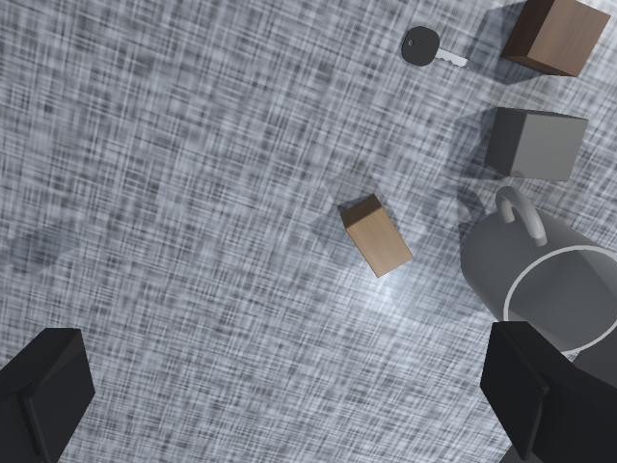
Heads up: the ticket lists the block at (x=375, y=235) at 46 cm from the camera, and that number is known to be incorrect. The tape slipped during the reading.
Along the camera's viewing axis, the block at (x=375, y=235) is 33.2 cm out.
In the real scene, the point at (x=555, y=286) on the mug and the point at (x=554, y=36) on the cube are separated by 20.3 cm, point to point.
